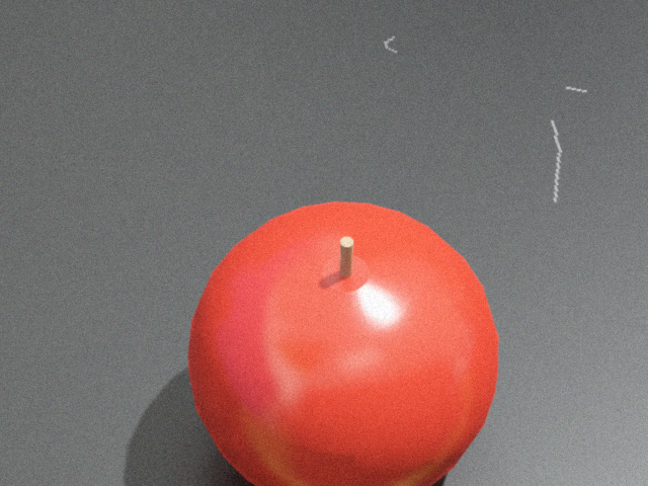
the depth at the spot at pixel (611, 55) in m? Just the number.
0.535
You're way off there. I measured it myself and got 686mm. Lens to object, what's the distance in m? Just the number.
0.686
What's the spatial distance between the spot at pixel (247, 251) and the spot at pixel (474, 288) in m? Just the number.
0.059
